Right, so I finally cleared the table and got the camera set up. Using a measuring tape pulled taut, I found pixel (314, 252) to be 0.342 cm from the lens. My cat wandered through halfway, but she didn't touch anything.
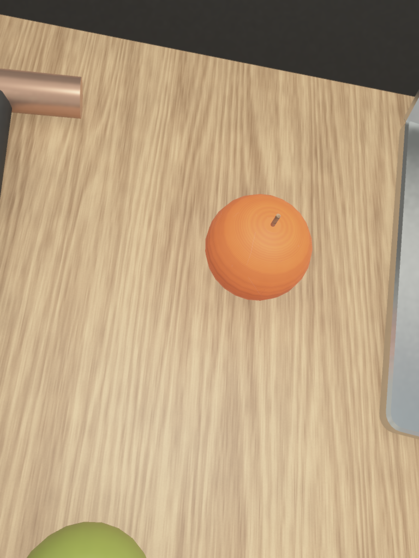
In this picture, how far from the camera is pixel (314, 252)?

That 0.342 cm doesn't fit this picture. I'd estimate 0.342 m.

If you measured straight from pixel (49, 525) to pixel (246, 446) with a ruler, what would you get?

Around 0.11 m.

